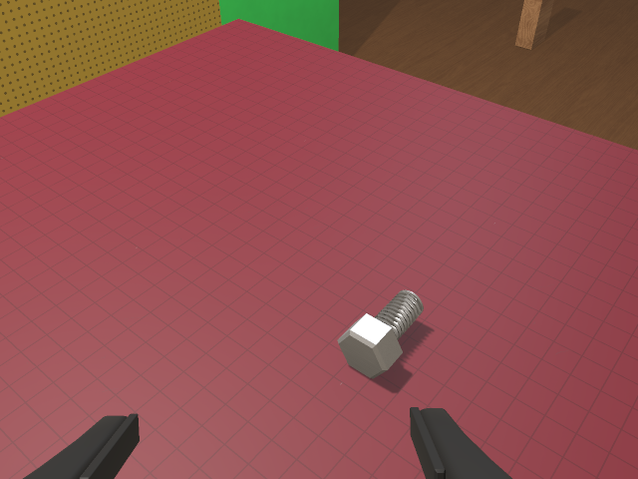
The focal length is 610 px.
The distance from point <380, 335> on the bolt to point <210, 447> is 4.4 inches.
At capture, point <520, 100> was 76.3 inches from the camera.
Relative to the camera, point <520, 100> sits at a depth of 76.3 inches.
